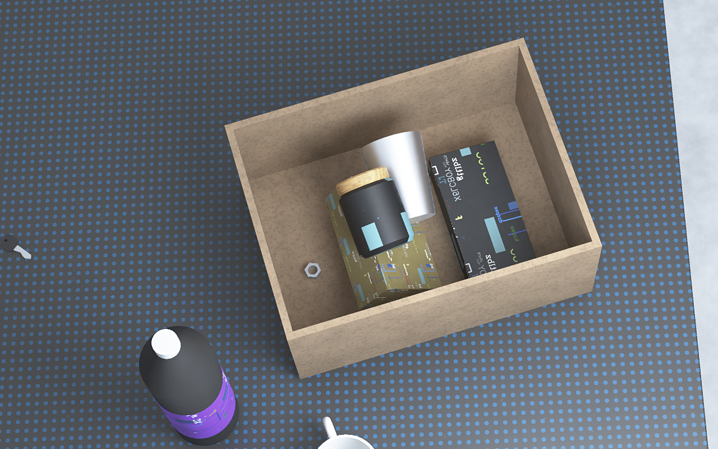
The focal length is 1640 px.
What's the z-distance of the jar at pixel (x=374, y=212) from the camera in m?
2.01 metres
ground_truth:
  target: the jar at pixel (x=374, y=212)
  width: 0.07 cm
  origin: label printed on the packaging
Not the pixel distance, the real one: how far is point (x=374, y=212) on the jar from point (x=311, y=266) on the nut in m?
0.2 metres
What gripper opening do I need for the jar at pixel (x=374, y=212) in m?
0.07 cm can't be right. It looks like about 0.07 metres.
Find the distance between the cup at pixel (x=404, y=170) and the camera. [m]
2.07 metres
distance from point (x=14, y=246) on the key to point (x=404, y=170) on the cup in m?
0.55 metres
